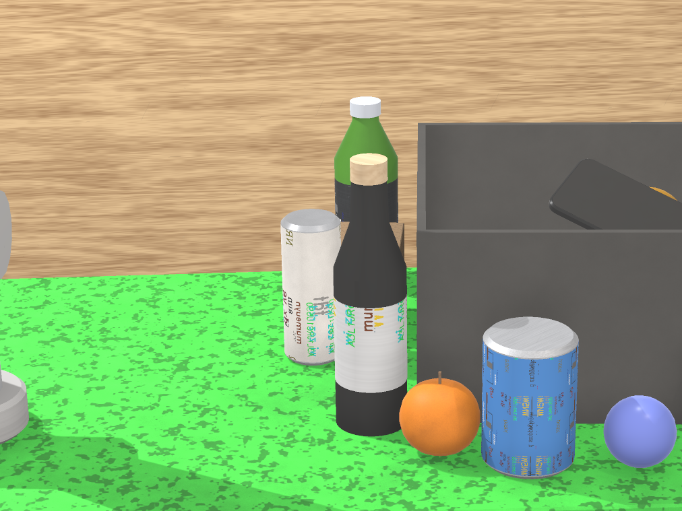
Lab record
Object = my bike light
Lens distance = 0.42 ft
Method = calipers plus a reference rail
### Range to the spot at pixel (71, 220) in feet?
It's about 6.8 ft away.

